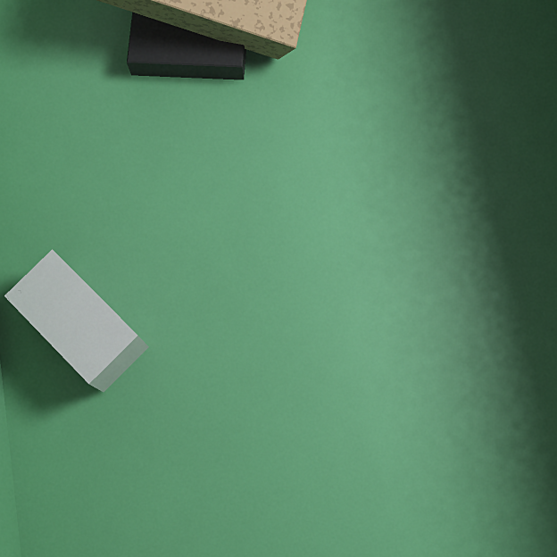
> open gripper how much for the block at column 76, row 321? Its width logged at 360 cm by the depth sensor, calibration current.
About 3.9 cm, going by the photo. Is 360 cm a typo?
